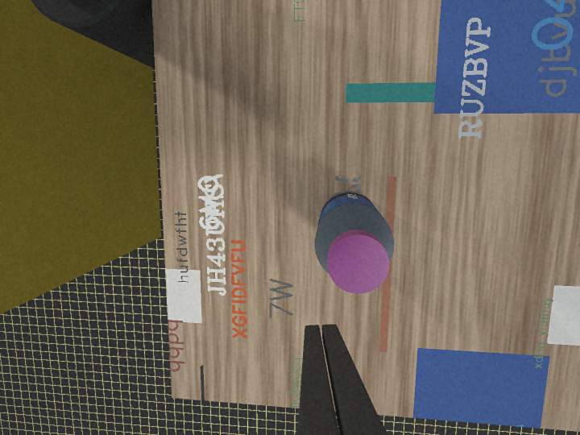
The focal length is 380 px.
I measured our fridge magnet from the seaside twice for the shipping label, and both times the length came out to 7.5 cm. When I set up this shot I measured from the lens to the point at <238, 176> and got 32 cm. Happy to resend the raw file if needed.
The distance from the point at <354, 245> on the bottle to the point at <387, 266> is 1.9 cm.
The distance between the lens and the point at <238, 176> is 32 cm.
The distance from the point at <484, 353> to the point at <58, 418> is 142.7 cm.
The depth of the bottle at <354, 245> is 18.4 cm.
